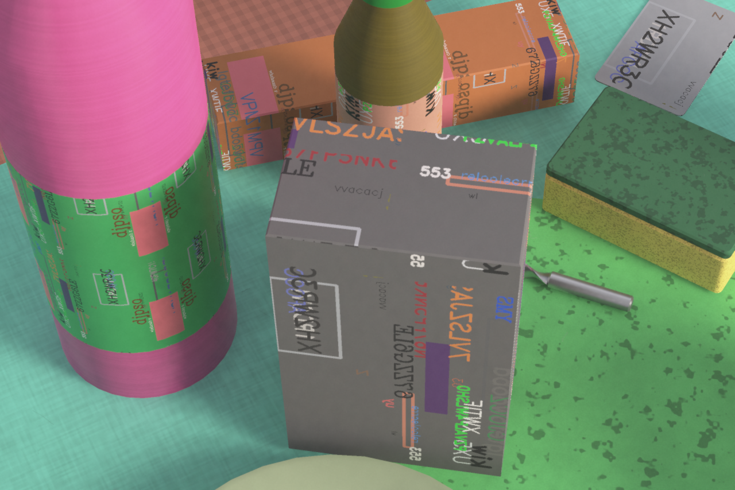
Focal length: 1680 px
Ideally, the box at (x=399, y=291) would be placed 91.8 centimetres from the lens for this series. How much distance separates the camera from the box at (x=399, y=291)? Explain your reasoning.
Physical size ≈ 10.1 cm
Edges: (270, 282), (520, 310)
Size in the image = sqrt((520 - 270)^2 + (310 - 282)^2) = 252 px
Depth = focal length * physical size / size in the image = 1680 * 10.1 / 252 = 67.3 cm
